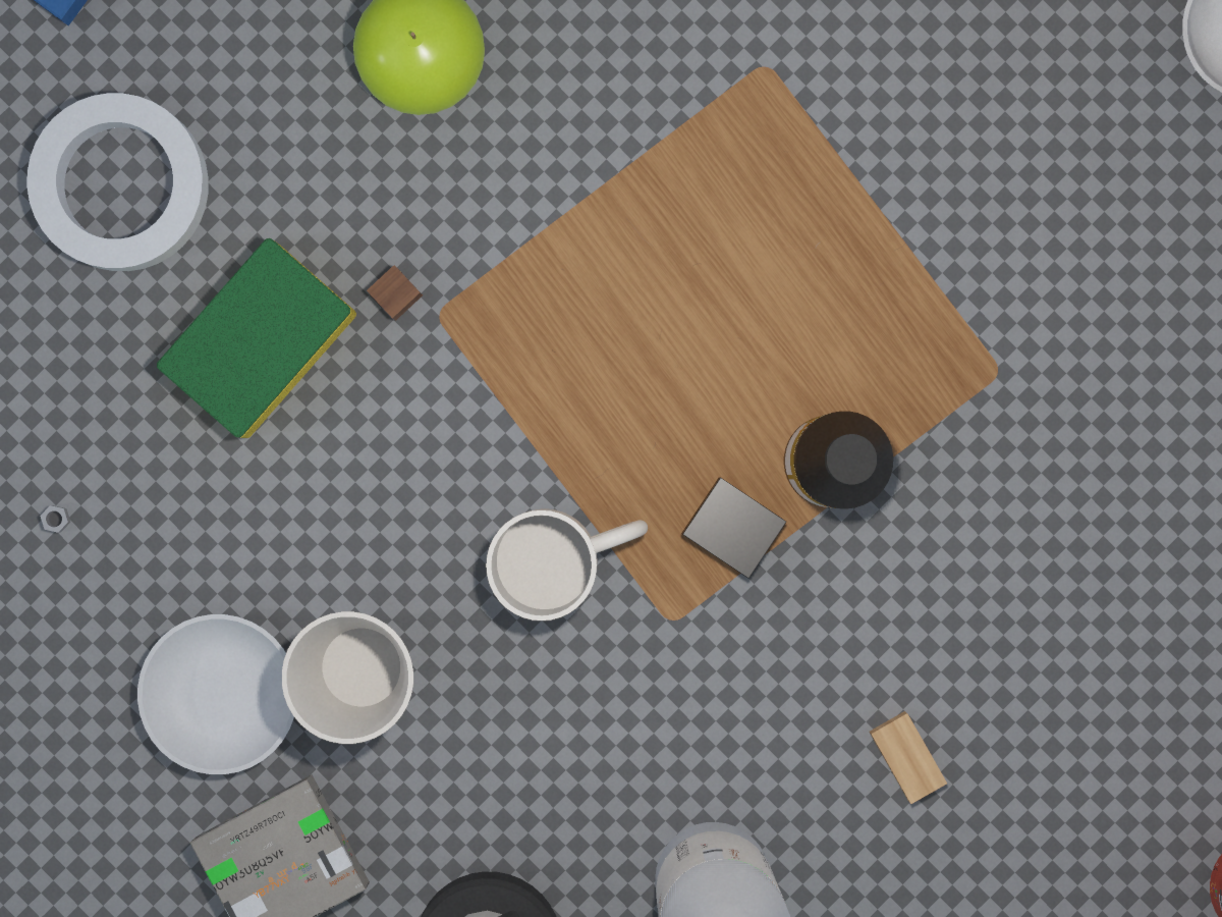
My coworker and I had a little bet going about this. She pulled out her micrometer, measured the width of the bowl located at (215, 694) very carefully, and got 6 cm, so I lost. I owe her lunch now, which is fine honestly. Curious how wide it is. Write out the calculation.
Real size ≈ 6.0 cm (given)
Answer: 6.0 cm
